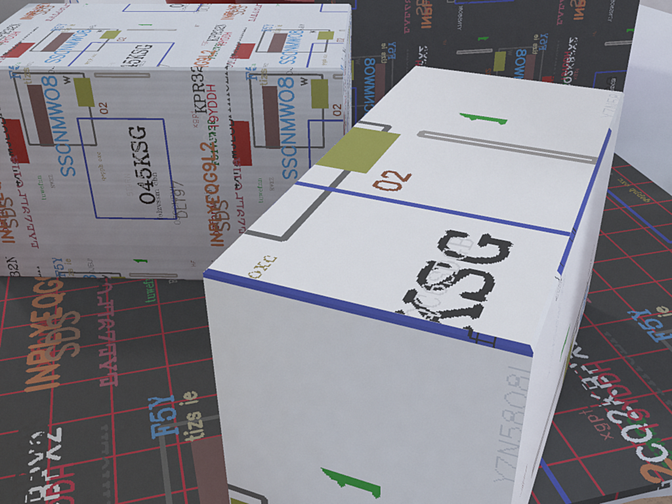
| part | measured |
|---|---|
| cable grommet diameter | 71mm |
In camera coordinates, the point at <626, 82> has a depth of 442mm.
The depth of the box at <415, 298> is 142mm.
